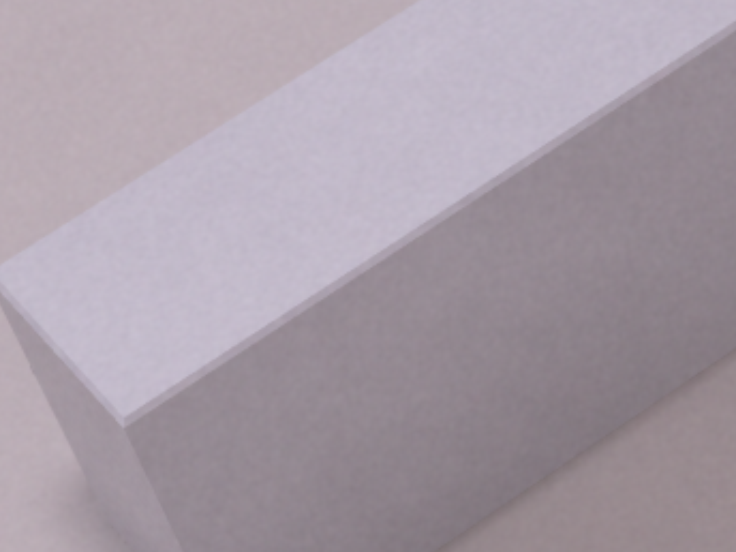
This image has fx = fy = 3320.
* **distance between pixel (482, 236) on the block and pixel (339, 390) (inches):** 0.6
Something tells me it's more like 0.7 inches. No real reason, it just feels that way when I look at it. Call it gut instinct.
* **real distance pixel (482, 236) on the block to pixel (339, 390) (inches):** 0.6
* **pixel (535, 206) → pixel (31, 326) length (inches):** 1.6
